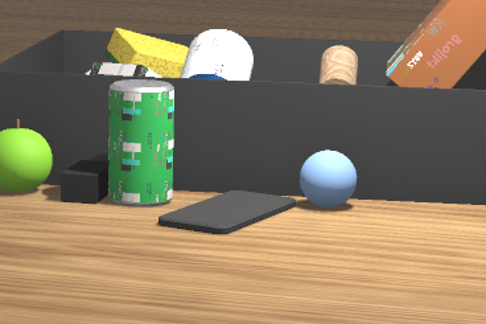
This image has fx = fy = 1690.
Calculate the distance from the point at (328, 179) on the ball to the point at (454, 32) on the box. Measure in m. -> approximately 0.28 m
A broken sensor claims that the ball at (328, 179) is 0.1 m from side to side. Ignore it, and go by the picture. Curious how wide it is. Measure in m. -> approximately 0.06 m
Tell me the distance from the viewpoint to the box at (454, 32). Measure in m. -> approximately 1.86 m
